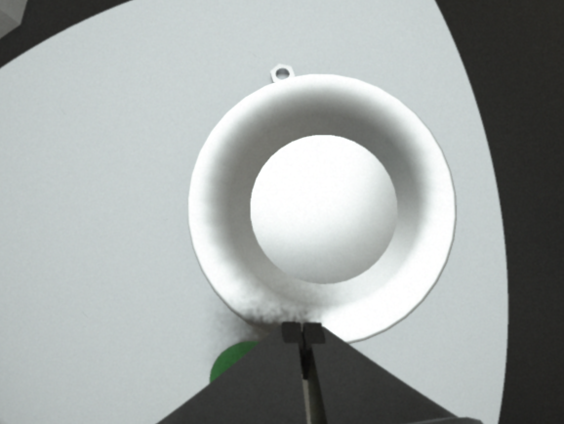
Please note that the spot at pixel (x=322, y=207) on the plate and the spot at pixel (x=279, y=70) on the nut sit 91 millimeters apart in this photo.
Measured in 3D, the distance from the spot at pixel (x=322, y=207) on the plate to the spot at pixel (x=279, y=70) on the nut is 91 millimeters.
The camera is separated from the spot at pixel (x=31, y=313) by 182 millimeters.
